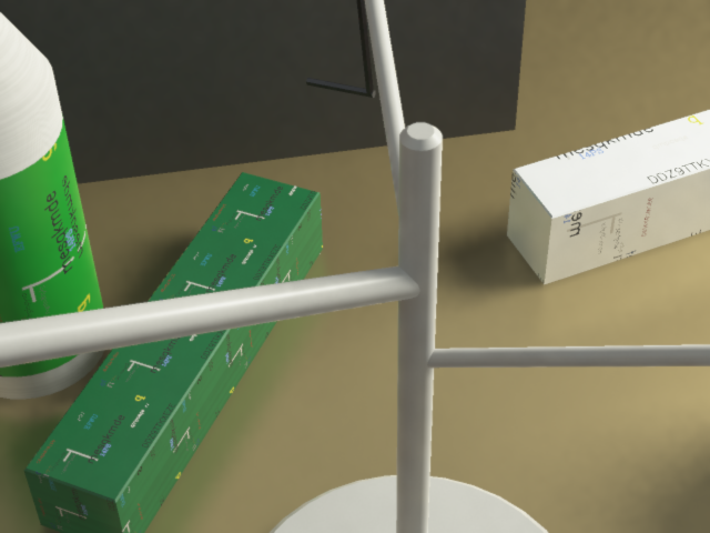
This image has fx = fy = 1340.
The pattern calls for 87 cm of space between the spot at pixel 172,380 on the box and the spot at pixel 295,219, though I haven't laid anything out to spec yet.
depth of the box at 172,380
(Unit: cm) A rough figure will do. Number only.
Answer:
55
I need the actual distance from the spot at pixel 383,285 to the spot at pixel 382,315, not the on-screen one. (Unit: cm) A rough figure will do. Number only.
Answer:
27
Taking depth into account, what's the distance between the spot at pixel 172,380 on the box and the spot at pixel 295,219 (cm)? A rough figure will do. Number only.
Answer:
11
